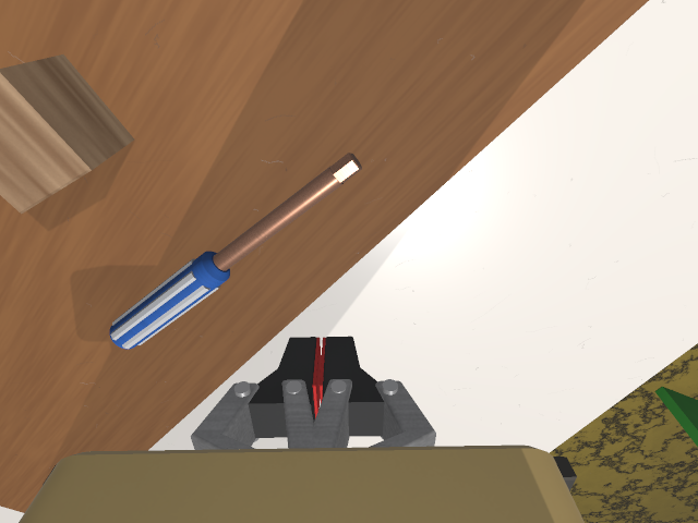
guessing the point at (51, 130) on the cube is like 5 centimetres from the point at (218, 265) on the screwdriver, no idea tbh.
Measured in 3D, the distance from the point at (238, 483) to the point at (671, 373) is 178 centimetres.
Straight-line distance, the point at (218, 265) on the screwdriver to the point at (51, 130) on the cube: 8 centimetres.
